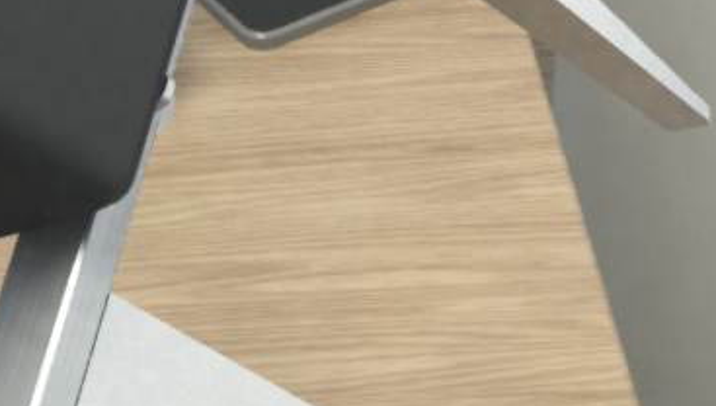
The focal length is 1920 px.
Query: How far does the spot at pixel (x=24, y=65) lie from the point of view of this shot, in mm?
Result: Roughly 221 millimetres
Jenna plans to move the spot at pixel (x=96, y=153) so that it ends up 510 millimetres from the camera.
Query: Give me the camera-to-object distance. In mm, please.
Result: Roughly 227 millimetres
